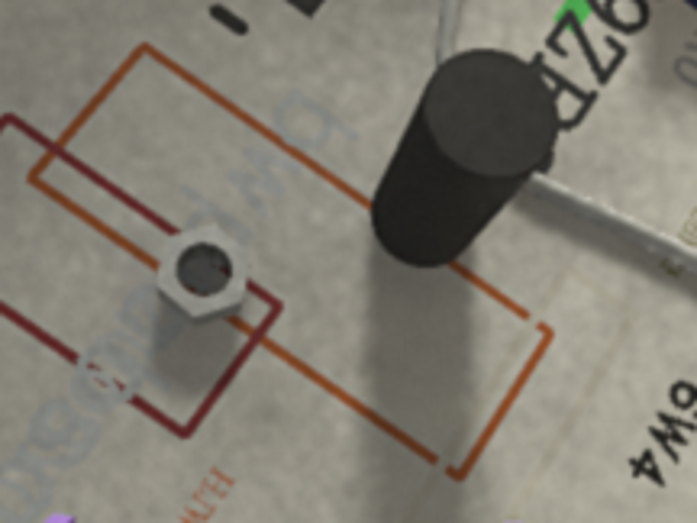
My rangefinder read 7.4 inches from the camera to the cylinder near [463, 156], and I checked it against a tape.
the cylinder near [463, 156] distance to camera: 7.4 inches
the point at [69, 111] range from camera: 9.6 inches
